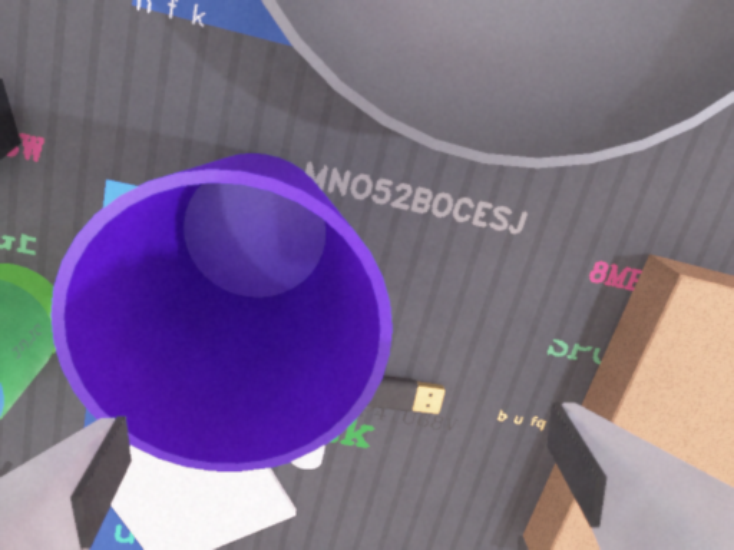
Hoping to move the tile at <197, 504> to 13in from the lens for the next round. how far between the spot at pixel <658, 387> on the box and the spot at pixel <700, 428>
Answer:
1.2in
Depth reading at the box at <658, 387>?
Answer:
10.2in
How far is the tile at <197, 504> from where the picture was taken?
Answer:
11.3in
